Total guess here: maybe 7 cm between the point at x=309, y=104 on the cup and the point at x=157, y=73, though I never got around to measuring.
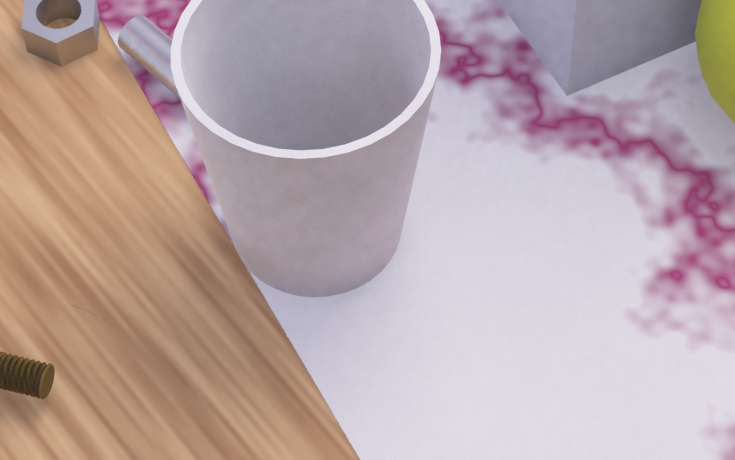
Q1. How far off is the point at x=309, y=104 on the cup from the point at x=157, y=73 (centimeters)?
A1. 6.6cm

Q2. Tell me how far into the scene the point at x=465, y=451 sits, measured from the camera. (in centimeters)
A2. 66.9cm

